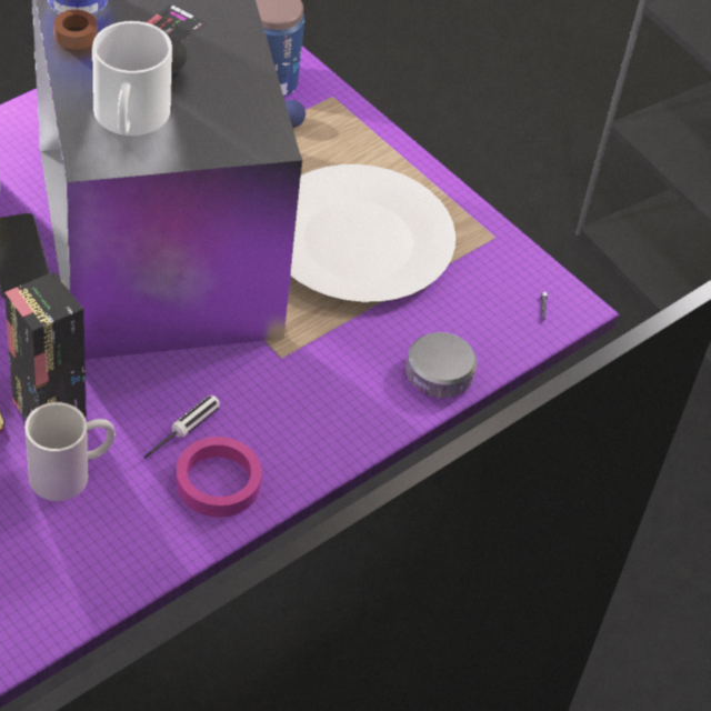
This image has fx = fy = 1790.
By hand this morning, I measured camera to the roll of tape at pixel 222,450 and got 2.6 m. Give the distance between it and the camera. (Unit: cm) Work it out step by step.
Depth ≈ 260.0 cm (from the question)
There's nothing to calculate: the depth is 260.0 cm.
